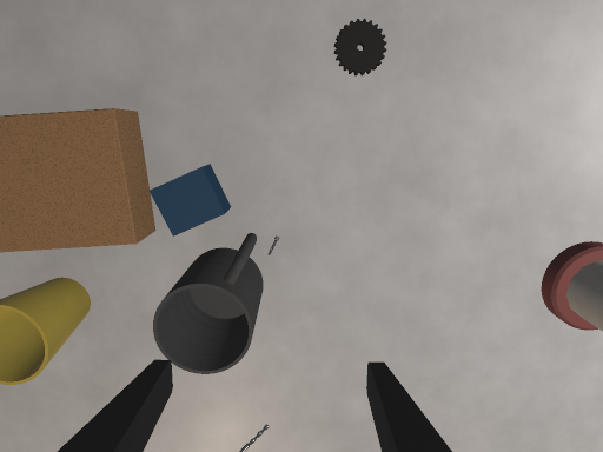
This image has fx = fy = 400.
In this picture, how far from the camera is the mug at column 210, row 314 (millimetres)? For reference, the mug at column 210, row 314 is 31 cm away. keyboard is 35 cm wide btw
310mm

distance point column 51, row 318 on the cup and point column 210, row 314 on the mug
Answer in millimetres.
105mm

